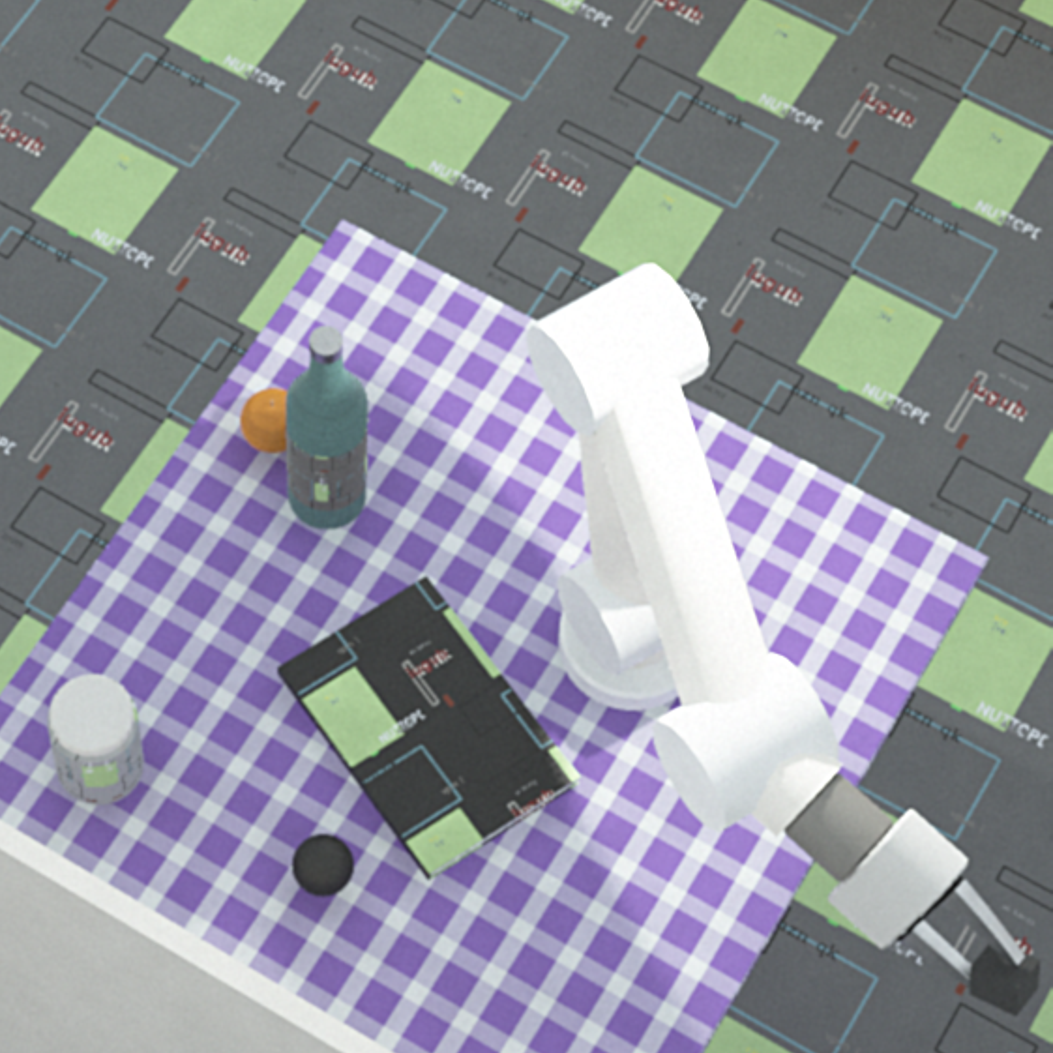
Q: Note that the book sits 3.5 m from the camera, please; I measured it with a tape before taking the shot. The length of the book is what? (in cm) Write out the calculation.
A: Distance from the camera = 350.0 cm (your figure)
Edges: (353, 621), (505, 830)
Size in pixels = sqrt((505 - 353)^2 + (830 - 621)^2) = 258 px
Focal length ≈ 3300 px
Physical size = distance from the camera * size in pixels / focal length = 350.0 * 258 / 3300 = 27.4 cm
